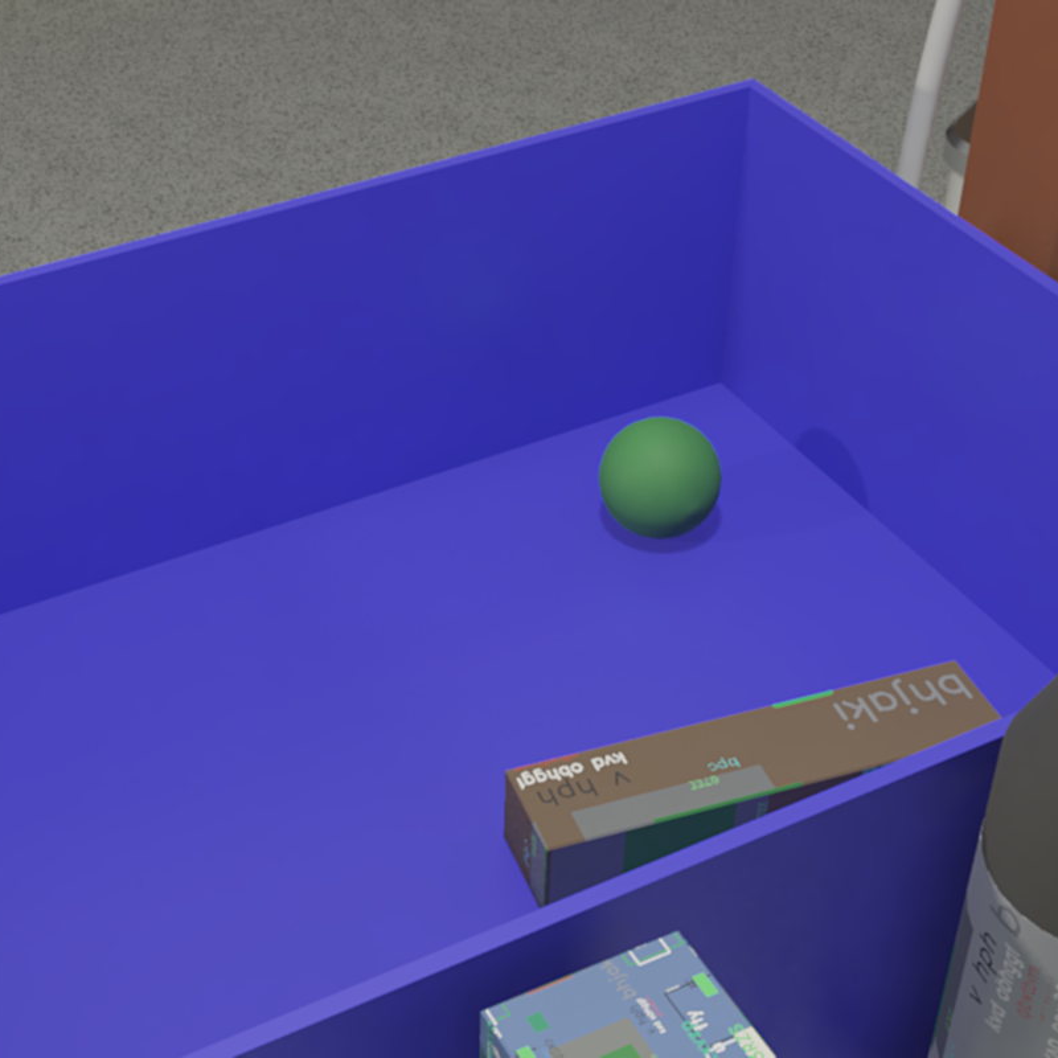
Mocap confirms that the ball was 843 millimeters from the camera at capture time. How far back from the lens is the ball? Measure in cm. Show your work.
Distance from the camera ≈ 84.3 cm (given)
No estimate is needed, so the answer is 84.3 cm.
